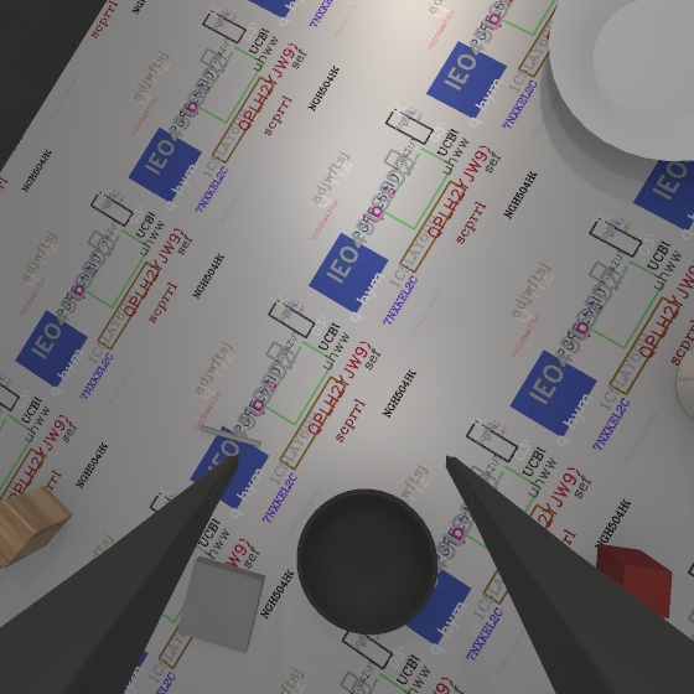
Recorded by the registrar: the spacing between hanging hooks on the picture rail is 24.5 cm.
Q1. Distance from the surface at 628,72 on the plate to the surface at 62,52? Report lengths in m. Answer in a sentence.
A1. The Euclidean distance from the surface at 628,72 on the plate to the surface at 62,52 measures 0.527 meters.

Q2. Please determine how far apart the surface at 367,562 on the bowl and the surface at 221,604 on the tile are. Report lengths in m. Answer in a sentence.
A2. The Euclidean distance from the surface at 367,562 on the bowl to the surface at 221,604 on the tile measures 0.102 meters.

